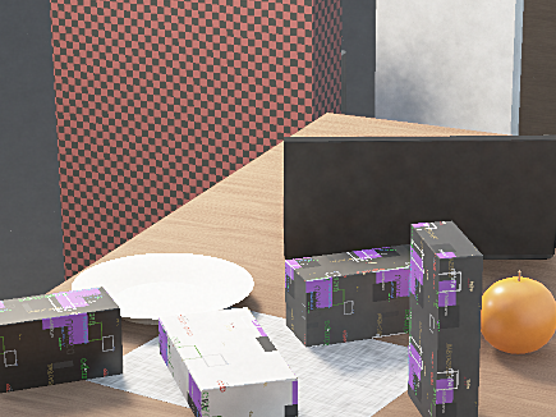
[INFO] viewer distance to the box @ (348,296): 1.88 metres
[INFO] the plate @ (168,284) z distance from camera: 2.04 metres
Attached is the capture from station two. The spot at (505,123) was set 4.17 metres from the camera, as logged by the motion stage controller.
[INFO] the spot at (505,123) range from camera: 4.17 metres
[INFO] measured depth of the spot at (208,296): 2.01 metres
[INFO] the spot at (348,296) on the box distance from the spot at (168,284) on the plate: 0.25 metres
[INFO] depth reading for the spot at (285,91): 3.64 metres
